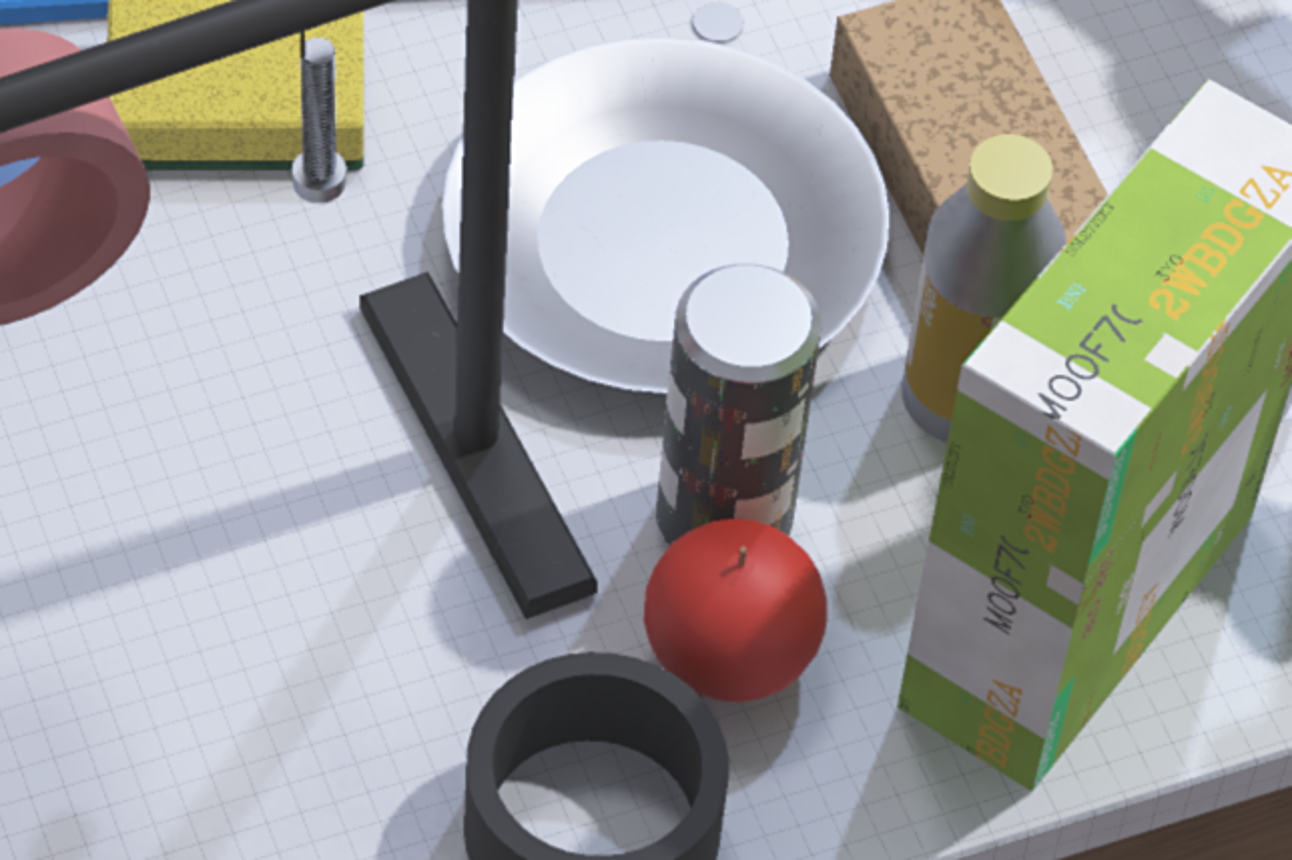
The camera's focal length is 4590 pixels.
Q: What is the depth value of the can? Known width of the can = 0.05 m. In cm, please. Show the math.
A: Real size ≈ 5.0 cm (your figure)
Opposite edges: (666, 400), (808, 414)
Apparent size = √((808 - 666)² + (414 - 400)²) = 143 px
Distance = focal length × real size / apparent size = 4590 × 5.0 / 143 = 160.5 cm
